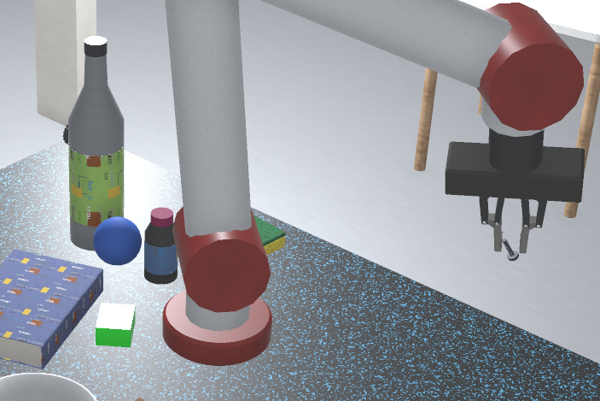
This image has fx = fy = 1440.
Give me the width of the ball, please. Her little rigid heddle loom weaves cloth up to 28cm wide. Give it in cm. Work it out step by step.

Depth: about 194.3 cm
Opposite edges: (100, 258), (134, 224)
Size in the image = sqrt((134 - 100)^2 + (258 - 224)^2) = 48 px
Actual size = depth * size in the image / focal length = 194.3 * 48 / 1440 = 6.5 cm
